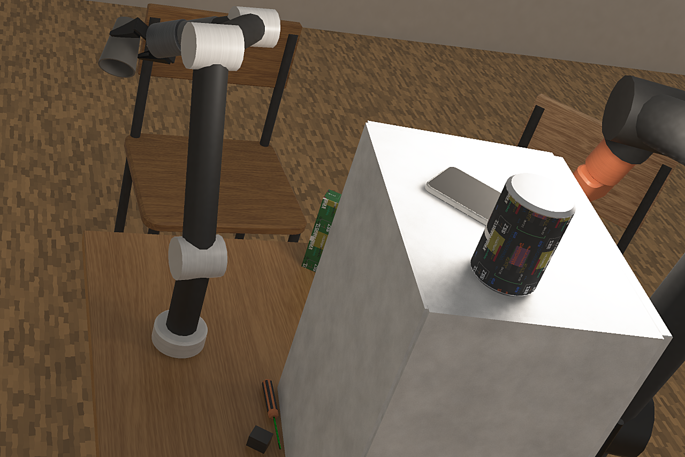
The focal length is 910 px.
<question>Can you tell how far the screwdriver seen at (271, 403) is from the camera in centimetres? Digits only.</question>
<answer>138</answer>
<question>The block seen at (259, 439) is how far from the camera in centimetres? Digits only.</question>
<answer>131</answer>
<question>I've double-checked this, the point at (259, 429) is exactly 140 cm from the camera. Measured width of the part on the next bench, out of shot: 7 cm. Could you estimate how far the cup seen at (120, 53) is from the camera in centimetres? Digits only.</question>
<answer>169</answer>
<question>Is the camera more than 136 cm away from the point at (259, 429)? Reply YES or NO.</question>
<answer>YES</answer>
